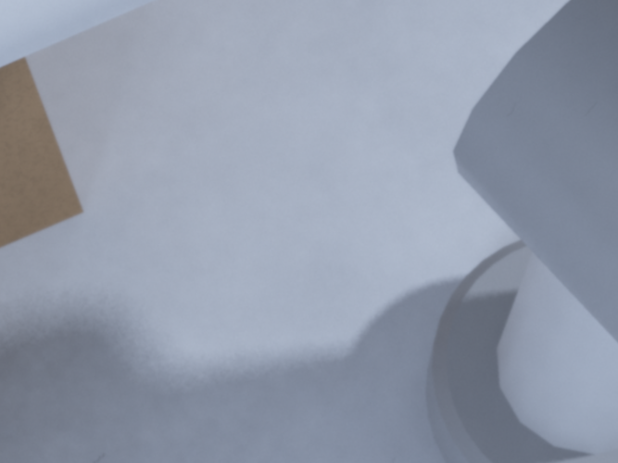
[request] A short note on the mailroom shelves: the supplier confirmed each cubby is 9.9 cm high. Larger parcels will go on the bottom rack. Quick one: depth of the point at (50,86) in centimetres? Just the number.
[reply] 49.9
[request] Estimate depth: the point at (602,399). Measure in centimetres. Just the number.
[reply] 36.4
